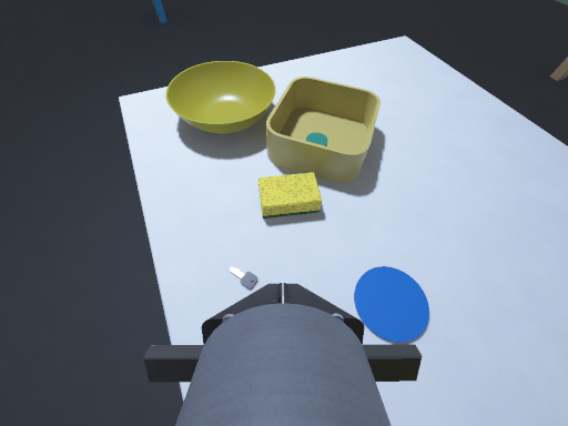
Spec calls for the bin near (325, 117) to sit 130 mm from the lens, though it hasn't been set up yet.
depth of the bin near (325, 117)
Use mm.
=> 513 mm.
